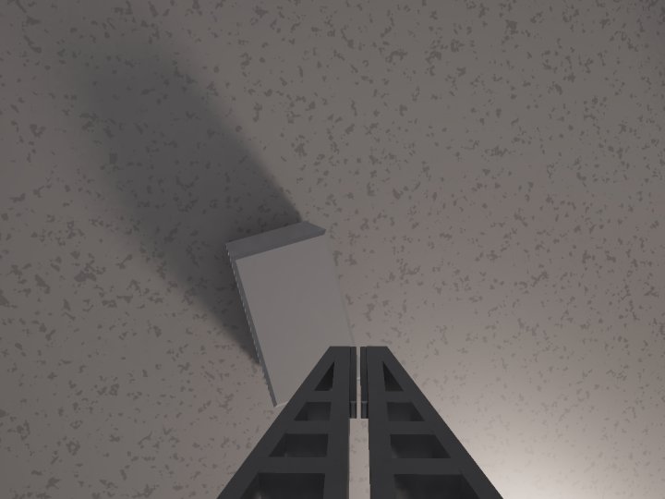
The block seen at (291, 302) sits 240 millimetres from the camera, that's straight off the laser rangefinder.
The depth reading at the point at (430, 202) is 305 millimetres.
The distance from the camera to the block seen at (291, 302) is 240 millimetres.
